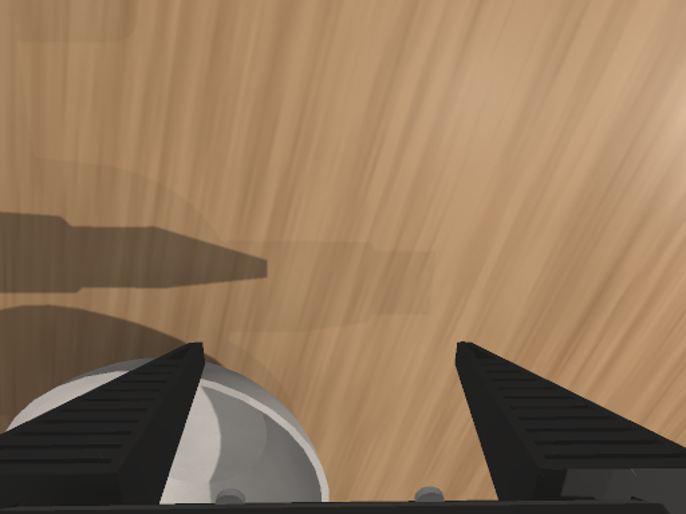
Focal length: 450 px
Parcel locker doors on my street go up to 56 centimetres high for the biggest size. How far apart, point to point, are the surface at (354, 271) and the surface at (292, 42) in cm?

around 8.7 centimetres

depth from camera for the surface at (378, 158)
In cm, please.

around 16.6 centimetres

